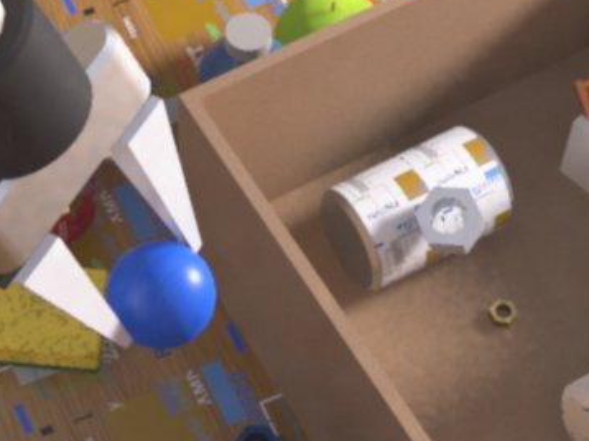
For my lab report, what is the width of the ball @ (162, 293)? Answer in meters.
0.052
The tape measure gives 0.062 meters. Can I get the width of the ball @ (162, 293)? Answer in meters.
0.062
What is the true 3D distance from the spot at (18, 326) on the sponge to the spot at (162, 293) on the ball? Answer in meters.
0.382
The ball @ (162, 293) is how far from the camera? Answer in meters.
1.257
